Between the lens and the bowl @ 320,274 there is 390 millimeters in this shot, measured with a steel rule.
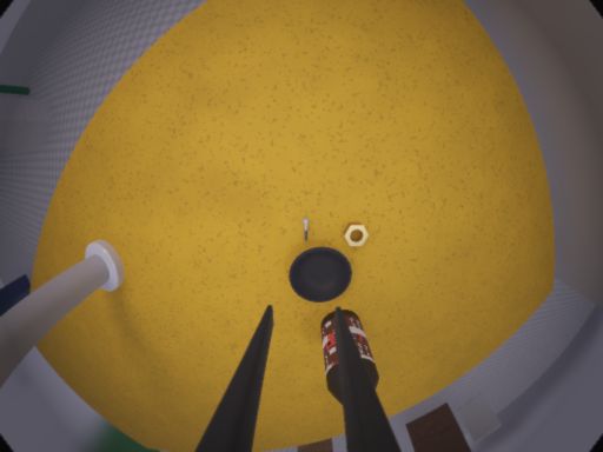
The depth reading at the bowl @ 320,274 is 390 millimeters.
